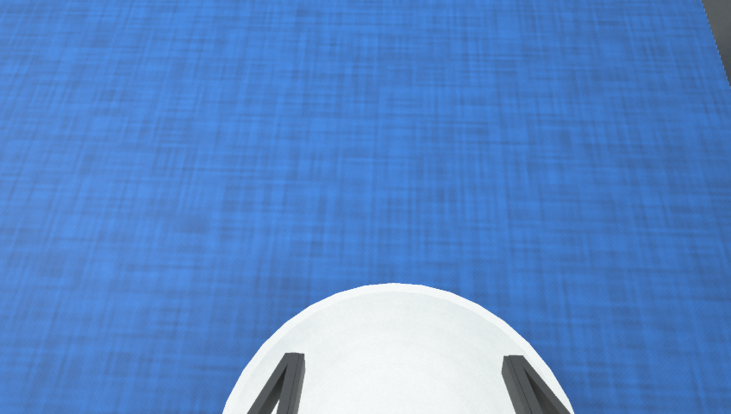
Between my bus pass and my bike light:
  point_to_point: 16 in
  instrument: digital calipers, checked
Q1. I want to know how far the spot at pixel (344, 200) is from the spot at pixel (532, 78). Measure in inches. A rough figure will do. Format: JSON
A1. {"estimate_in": 5}

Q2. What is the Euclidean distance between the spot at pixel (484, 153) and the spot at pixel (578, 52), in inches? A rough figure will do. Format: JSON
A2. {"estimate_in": 3}

